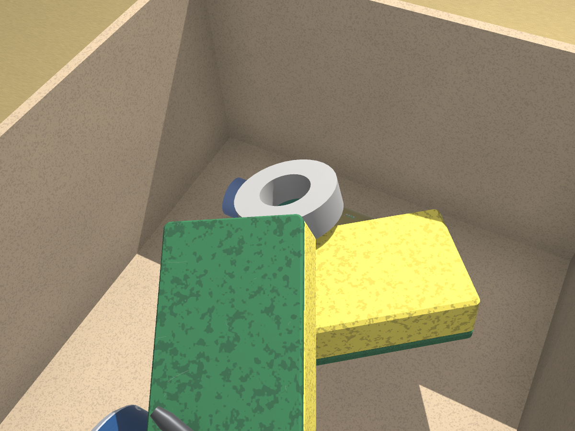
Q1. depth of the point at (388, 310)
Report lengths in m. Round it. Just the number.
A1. 0.33

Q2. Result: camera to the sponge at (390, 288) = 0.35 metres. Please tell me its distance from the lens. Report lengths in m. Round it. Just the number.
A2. 0.35

